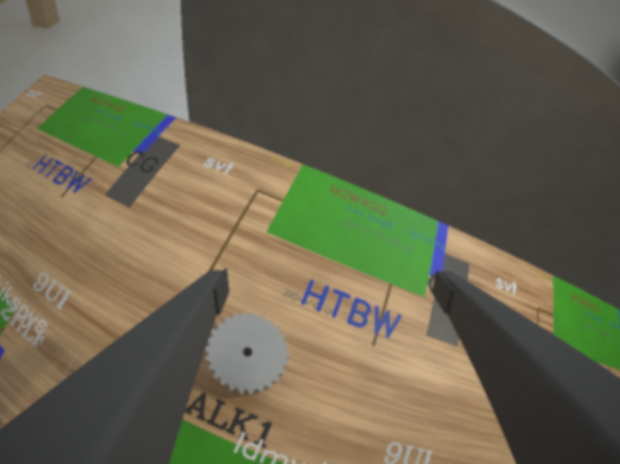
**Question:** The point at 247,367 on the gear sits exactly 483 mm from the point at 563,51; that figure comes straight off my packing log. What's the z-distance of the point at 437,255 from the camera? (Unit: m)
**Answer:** Approximately 0.231 m

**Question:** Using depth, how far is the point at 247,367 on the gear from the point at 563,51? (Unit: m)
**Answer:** 0.483 m

